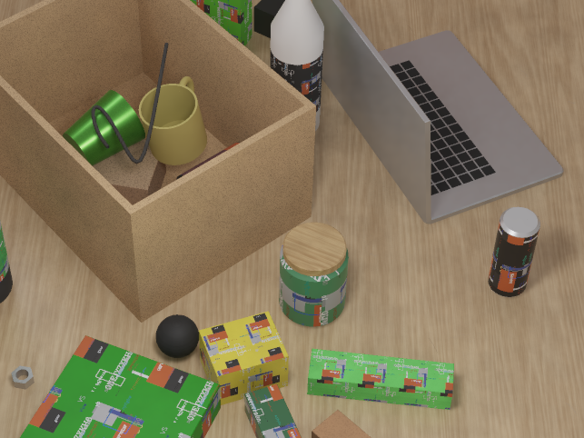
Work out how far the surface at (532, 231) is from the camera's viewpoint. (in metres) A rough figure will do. around 1.9 m
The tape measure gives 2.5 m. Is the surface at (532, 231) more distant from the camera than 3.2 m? no
